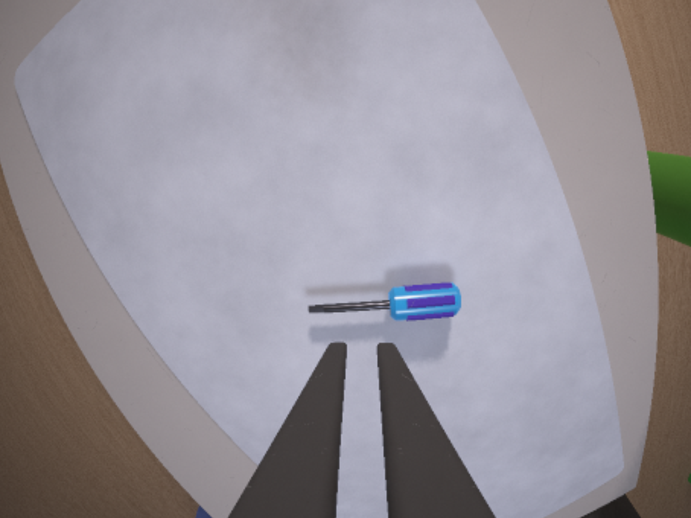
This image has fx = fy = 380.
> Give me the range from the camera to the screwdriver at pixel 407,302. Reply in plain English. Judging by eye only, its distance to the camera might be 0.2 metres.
Somewhere near 0.233 metres.
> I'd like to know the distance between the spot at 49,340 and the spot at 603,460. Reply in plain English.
That's roughly 1.833 metres.
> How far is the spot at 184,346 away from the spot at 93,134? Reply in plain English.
I'd say 0.17 metres.
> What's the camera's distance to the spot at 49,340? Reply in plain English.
Around 1.282 metres.
